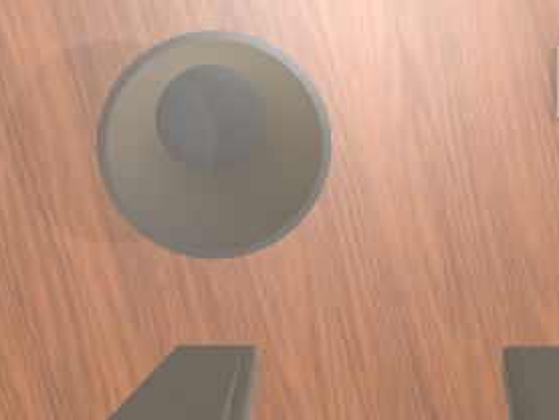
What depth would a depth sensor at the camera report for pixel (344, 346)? roughly 0.42m
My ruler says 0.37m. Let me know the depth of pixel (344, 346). 0.37m
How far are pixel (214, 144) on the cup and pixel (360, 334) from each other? roughly 0.105m
